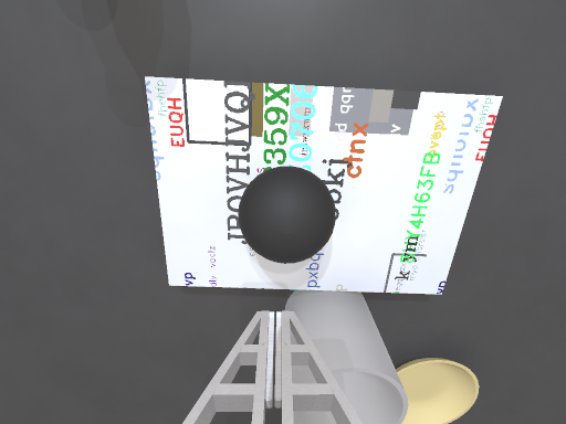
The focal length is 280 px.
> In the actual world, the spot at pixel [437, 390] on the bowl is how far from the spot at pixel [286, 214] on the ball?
roughly 28.2 cm
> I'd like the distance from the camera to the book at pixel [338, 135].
roughly 17.6 cm
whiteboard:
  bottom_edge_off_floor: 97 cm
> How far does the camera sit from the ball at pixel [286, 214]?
roughly 13.6 cm
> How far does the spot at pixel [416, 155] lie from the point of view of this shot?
roughly 18.2 cm
